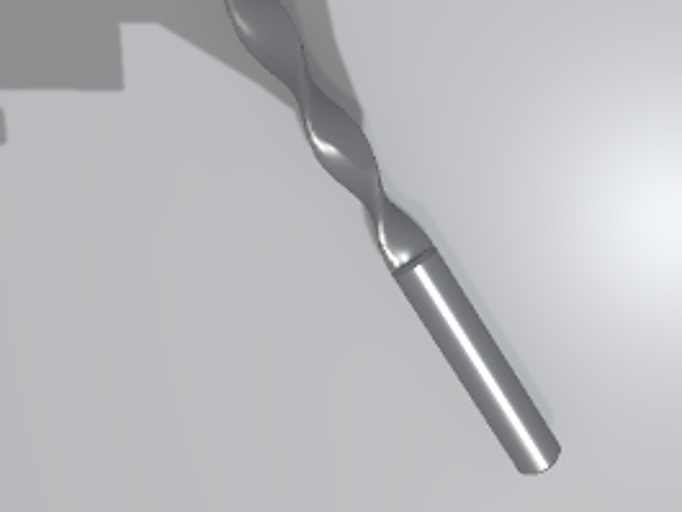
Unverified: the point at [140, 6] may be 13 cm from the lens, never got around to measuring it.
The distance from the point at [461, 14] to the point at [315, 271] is 6 cm.
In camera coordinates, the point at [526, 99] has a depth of 19 cm.
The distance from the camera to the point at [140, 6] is 19 cm.
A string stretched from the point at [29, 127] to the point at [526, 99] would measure 9 cm.
